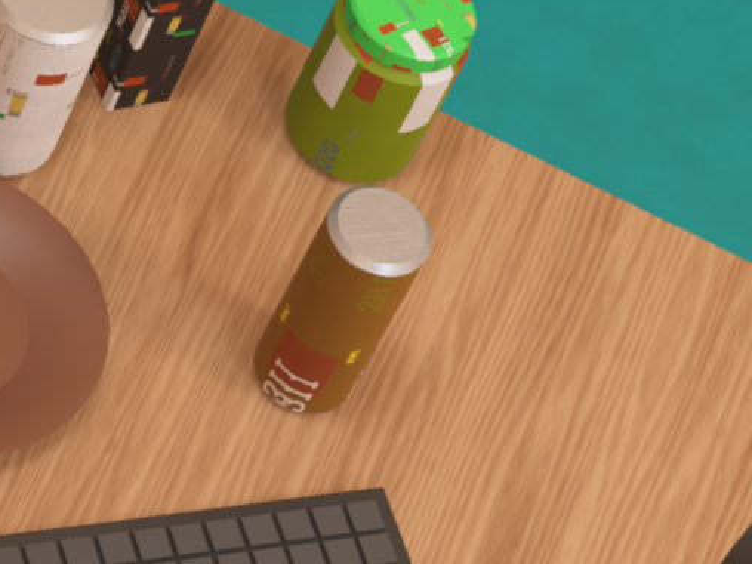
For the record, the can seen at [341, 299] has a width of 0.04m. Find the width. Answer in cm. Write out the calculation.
True size = 4.0 cm (your figure)
No estimate is needed, so the answer is 4.0 cm.
